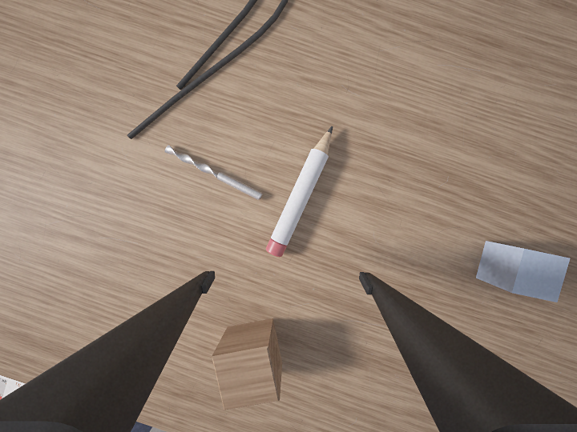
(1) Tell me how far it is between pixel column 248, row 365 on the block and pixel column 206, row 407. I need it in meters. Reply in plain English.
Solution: roughly 0.088 metres
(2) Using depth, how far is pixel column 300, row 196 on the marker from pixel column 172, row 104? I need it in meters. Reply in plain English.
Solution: It's about 0.121 metres.
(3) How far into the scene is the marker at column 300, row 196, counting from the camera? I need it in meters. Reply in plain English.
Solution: Depth: 0.168 metres.
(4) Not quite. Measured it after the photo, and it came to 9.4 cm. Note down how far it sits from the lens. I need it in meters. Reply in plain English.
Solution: 0.094 metres, going by the figure you gave.
